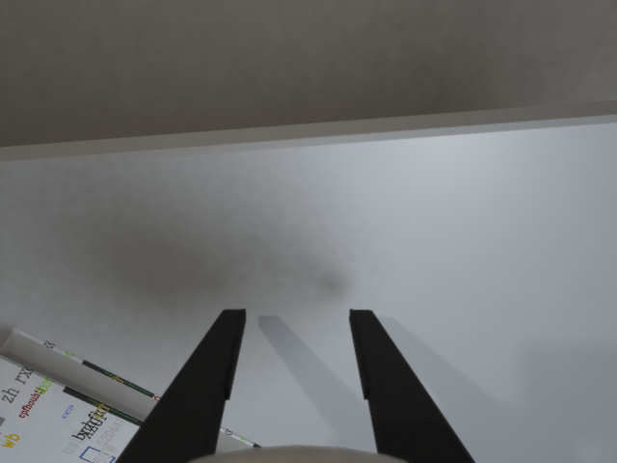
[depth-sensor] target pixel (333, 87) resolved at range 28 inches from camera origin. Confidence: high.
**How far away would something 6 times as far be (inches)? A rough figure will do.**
168

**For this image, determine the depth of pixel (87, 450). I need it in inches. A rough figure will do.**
5

